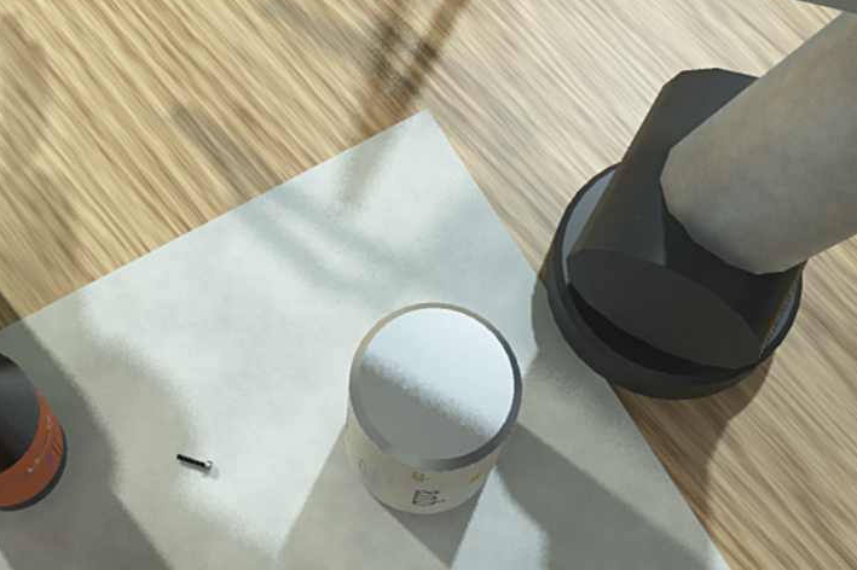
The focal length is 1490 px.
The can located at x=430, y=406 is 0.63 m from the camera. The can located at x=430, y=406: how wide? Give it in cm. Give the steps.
Distance: about 63.0 cm (your figure)
Endpoints: (351, 369), (503, 445)
Apparent size = sqrt((503 - 351)^2 + (445 - 369)^2) = 170 px
Real size = distance * apparent size / focal length = 63.0 * 170 / 1490 = 7.2 cm
